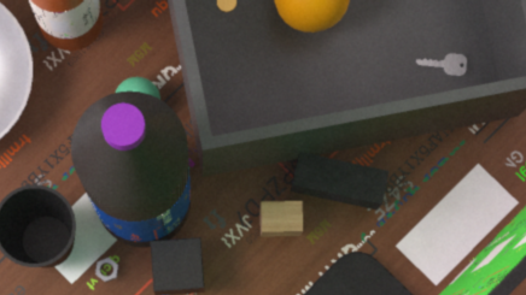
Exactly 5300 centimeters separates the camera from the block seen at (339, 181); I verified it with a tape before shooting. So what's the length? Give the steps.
5300 centimeters can't be right, so I'll go by the picture.
Distance ~ 117.5 cm
Endpoints: (294, 171), (384, 190)
Size in pixels = sqrt((384 - 294)**2 + (190 - 171)**2) = 92 px
Focal length ~ 1300 px
Physical size = distance * size in pixels / focal length = 117.5 * 92 / 1300 = 8.3 cm
